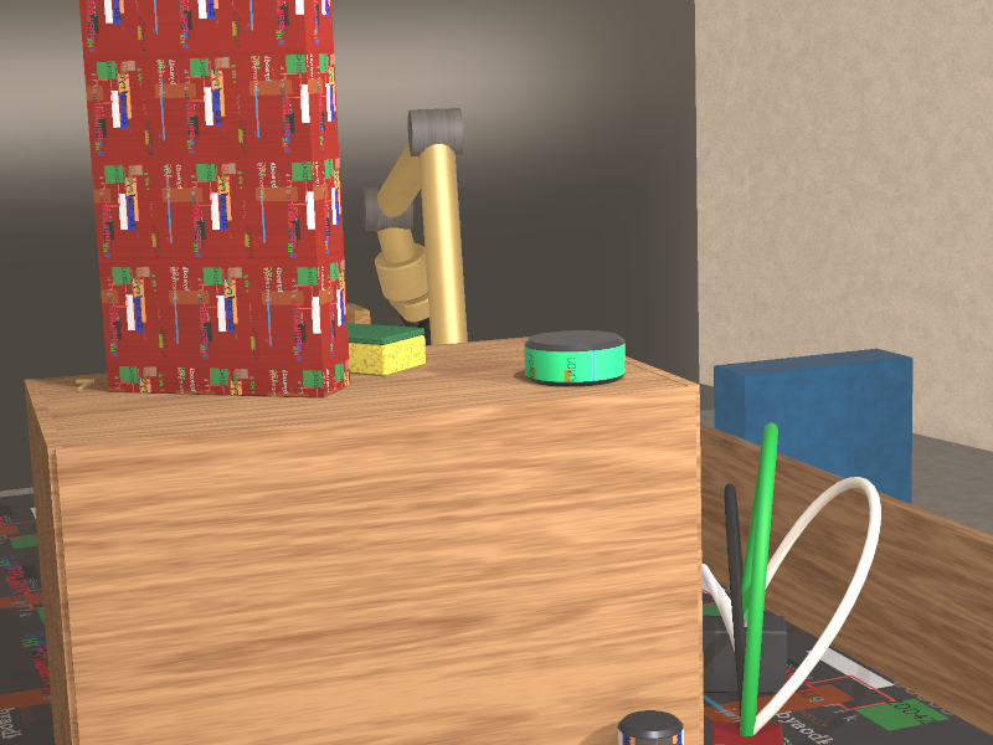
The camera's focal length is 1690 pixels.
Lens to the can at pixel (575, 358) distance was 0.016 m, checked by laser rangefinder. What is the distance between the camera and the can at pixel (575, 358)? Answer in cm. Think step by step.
0.016 m can't be right, so I'll go by the picture.
Physical size ≈ 8.3 cm
Endpoints: (525, 358), (624, 358)
Size in the image = 624 − 525 = 99 px
Distance = focal length × physical size ÷ size in the image = 1690 × 8.3 ÷ 99 = 141.7 cm
